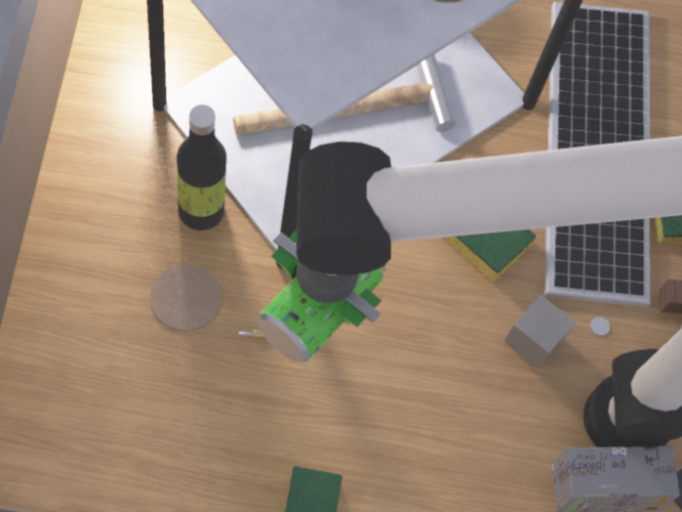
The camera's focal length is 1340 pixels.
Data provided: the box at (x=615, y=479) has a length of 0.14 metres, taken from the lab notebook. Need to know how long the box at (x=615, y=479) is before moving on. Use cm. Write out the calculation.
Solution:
Actual size = 14.0 cm, as given
Answer: 14.0 cm
